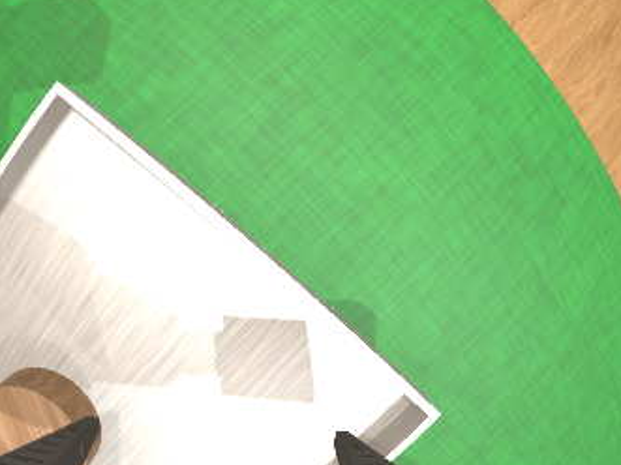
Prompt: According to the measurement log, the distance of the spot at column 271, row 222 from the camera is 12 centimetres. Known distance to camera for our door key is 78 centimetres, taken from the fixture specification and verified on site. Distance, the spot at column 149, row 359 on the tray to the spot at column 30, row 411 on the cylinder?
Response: approx. 4 centimetres

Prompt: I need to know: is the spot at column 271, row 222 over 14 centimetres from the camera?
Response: nope

